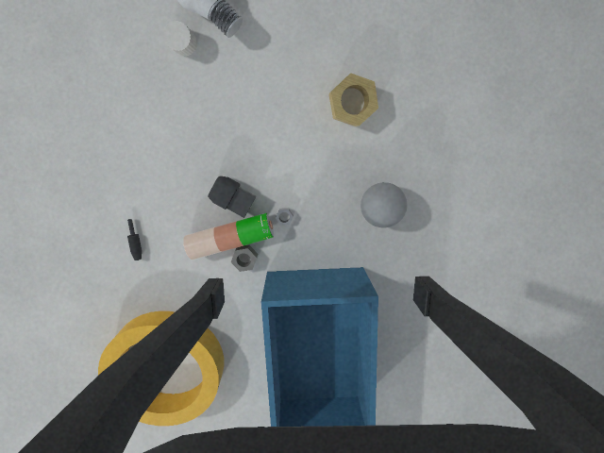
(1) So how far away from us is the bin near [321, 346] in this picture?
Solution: 312 mm.
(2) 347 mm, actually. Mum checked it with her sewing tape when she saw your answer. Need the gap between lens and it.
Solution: 347 mm.
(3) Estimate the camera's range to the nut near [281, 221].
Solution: 309 mm.
